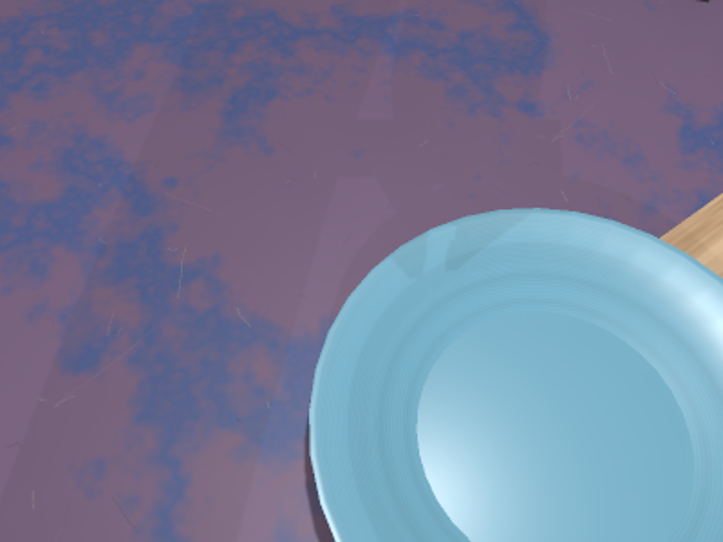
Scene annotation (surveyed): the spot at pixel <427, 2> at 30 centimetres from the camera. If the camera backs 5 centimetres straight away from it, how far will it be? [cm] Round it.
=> 35
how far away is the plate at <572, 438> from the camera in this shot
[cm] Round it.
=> 19
